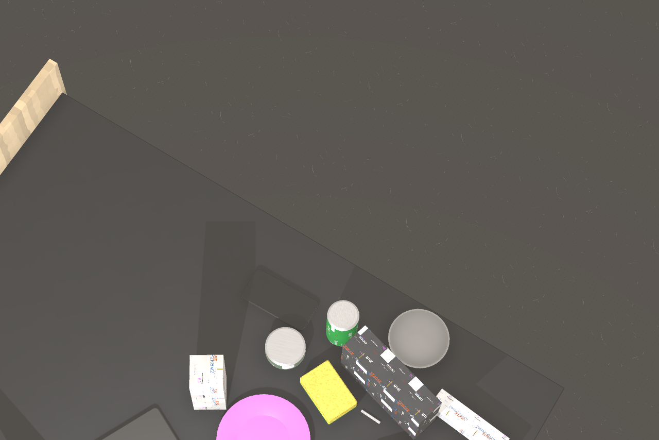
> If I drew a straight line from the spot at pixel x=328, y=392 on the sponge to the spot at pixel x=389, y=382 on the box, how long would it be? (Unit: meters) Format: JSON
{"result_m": 0.16}
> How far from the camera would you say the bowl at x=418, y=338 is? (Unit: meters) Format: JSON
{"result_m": 3.31}
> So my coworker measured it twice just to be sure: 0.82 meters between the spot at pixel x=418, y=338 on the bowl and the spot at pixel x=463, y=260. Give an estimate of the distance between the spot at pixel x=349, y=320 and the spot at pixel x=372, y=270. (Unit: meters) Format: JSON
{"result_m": 0.89}
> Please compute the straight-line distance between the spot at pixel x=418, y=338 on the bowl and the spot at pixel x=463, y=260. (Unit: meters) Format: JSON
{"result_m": 0.82}
